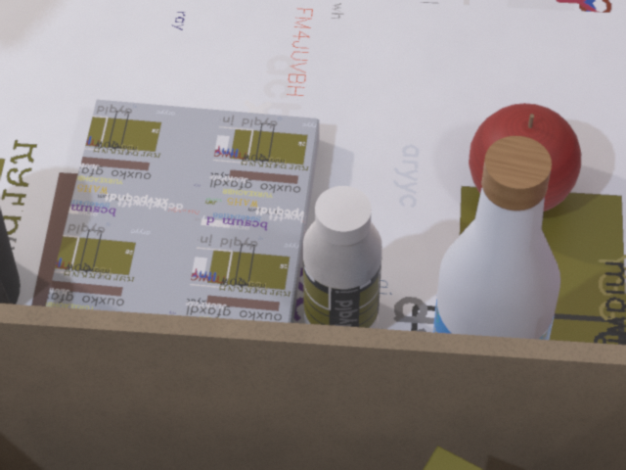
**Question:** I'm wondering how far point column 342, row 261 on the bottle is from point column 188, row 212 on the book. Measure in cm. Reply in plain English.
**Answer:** The distance is about 13.8 cm.

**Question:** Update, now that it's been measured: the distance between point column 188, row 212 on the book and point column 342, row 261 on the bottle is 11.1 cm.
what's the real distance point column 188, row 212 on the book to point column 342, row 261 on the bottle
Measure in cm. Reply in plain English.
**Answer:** Straight line: 11.1 cm.

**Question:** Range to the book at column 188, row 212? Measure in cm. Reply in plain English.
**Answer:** The camera is 79.6 cm from the book at column 188, row 212.

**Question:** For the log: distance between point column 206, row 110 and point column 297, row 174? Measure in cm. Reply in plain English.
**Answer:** It comes to 6.2 cm.

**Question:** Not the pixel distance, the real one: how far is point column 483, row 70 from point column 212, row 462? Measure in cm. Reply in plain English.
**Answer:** Straight line: 28.3 cm.

